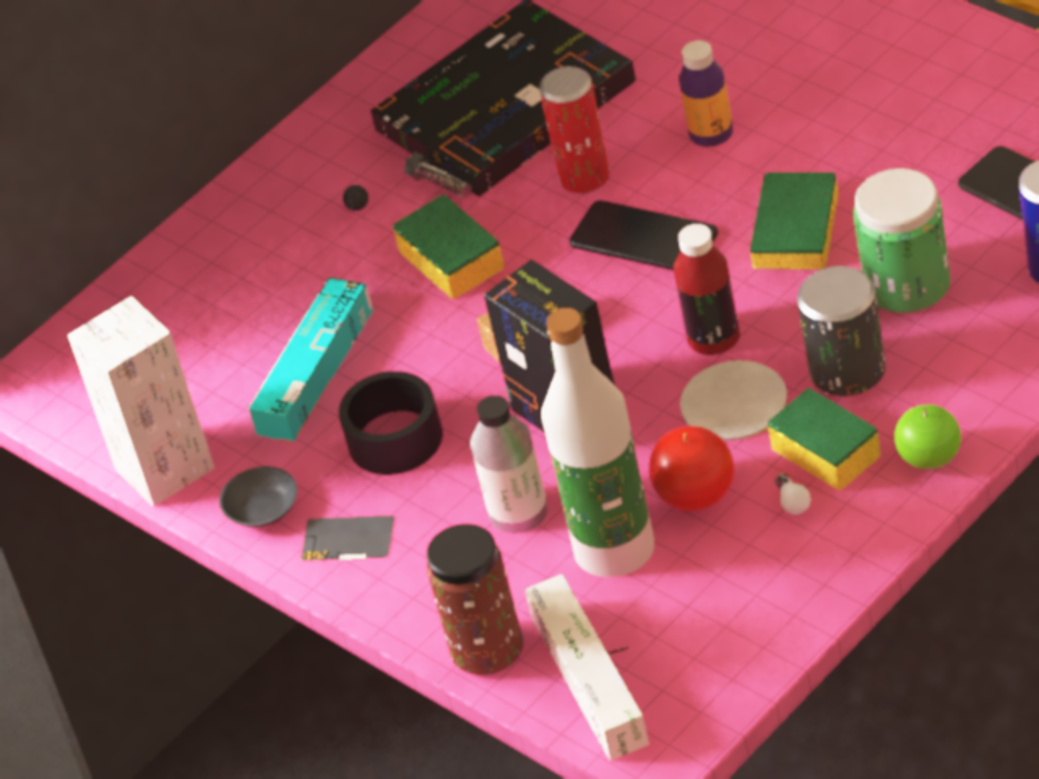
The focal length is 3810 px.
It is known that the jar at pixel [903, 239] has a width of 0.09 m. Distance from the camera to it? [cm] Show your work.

Actual size: about 9.0 cm (your figure)
Edges: (859, 246), (943, 234)
Apparent size = sqrt((943 - 859)^2 + (246 - 234)^2) = 85 px
Depth = focal length * actual size / apparent size = 3810 * 9.0 / 85 = 403.4 cm
